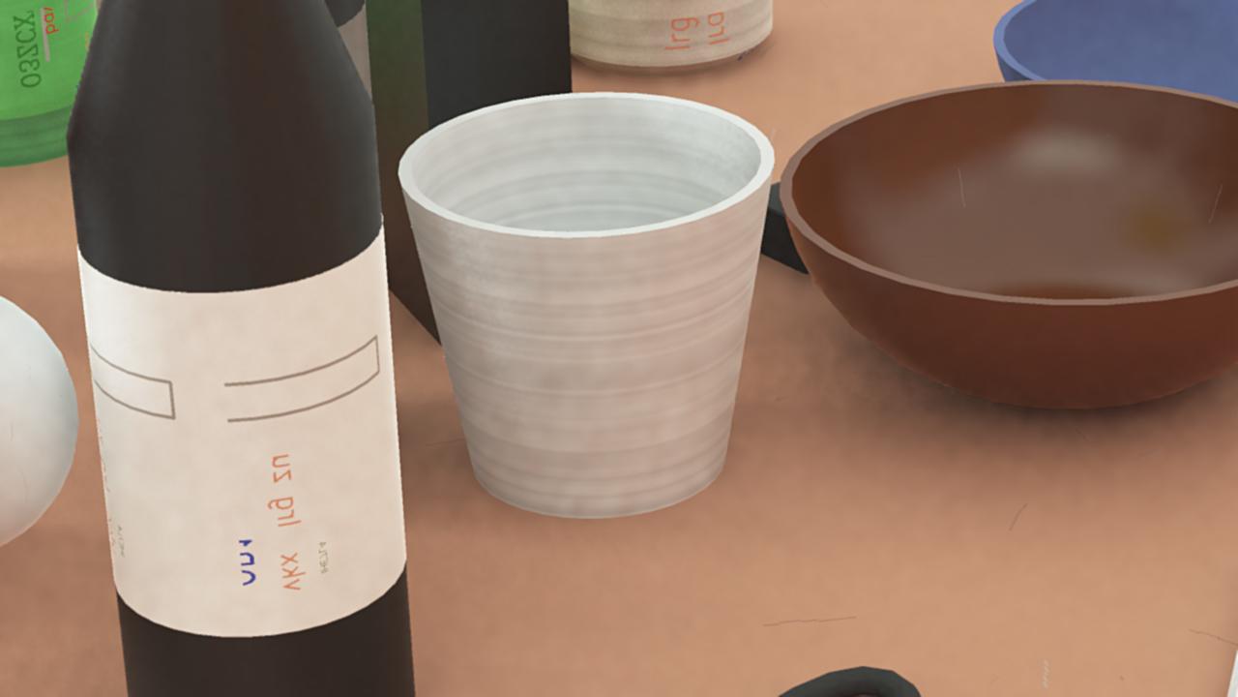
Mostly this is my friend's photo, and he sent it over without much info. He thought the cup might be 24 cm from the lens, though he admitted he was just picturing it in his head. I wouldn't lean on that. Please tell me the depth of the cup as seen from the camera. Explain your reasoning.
Physical size ≈ 7.6 cm
Edge pixels: (423, 275), (746, 328)
Size in the image = √((746 - 423)² + (328 - 275)²) = 327 px
Focal length ≈ 3530 px
Depth = focal length × physical size / size in the image = 3530 × 7.6 / 327 = 82.0 cm
